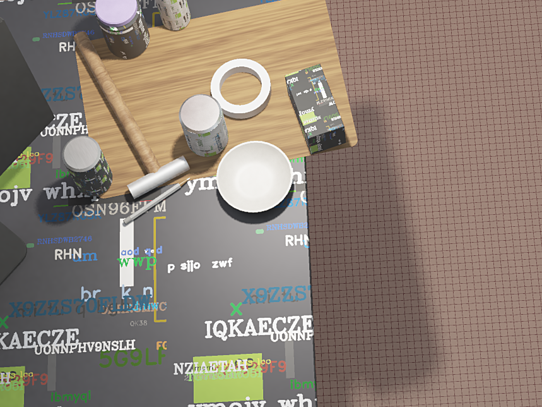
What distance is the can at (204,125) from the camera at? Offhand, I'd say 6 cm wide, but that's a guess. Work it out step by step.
Real span ≈ 7.3 cm
Opposite edges: (183, 132), (224, 118)
Span in pixels = √((224 - 183)² + (132 - 118)²) = 43 px
Focal length ≈ 1550 px
Distance = focal length · real span / span in pixels = 1550 · 7.3 / 43 = 263.1 cm
